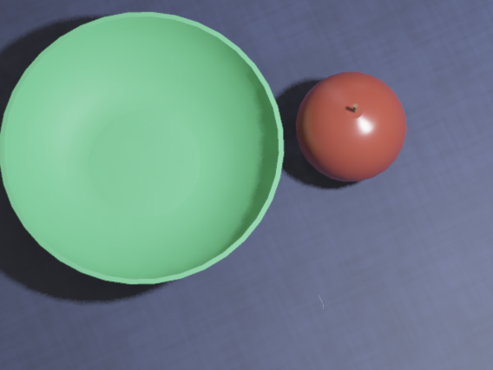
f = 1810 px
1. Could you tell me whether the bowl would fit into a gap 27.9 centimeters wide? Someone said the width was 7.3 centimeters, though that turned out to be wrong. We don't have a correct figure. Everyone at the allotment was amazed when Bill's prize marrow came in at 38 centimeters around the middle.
Yes
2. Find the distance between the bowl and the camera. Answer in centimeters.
118.1 centimeters
